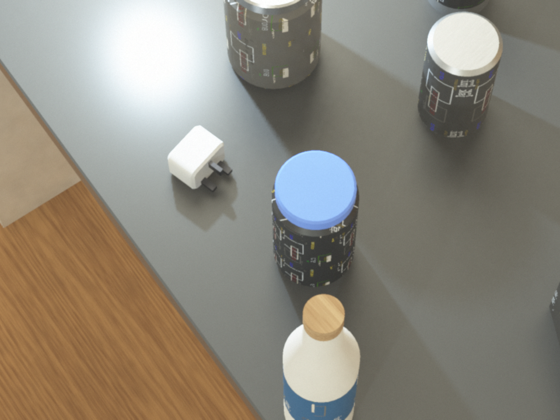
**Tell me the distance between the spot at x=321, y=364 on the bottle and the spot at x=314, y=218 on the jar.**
141 millimeters.

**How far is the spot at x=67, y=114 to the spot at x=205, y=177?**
150 millimeters.

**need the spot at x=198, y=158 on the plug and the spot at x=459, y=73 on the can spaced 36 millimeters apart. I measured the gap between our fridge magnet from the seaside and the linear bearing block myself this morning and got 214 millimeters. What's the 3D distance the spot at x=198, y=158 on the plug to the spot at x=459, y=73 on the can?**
248 millimeters.

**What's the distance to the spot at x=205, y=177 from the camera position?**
1341 millimeters.

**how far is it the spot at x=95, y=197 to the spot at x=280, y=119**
188 millimeters.

